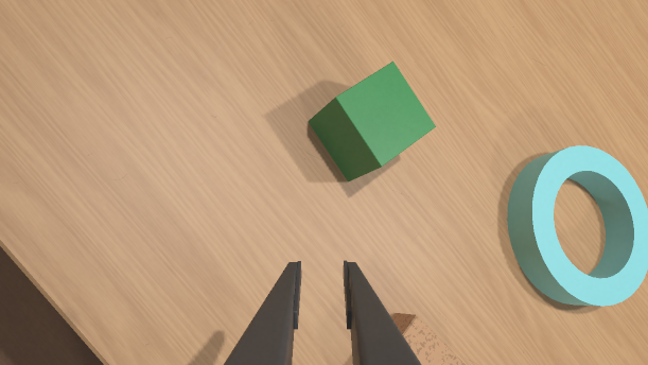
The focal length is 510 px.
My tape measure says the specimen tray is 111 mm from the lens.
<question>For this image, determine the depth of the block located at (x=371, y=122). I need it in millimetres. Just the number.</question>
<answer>279</answer>
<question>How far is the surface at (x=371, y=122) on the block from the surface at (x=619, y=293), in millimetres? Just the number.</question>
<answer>223</answer>
